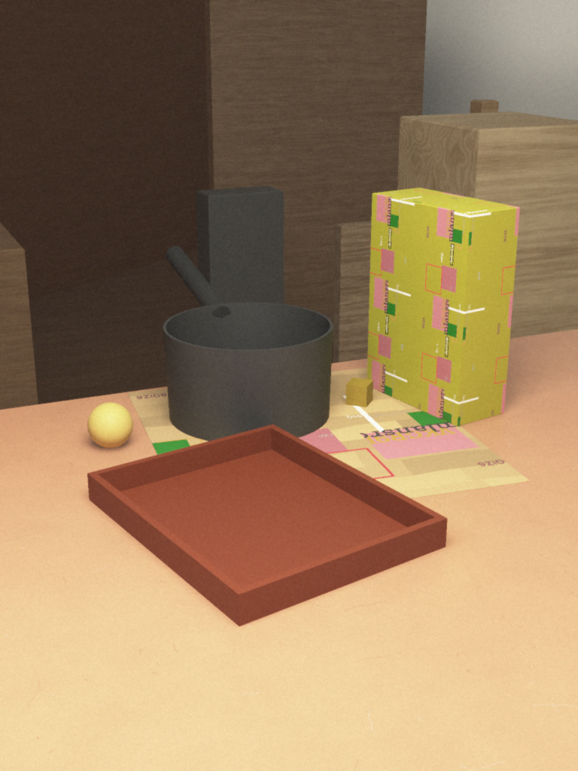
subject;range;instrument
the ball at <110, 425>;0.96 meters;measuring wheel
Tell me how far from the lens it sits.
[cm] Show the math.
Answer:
Depth = 96.0 cm, as given
There's nothing to calculate: the depth is 96.0 cm.
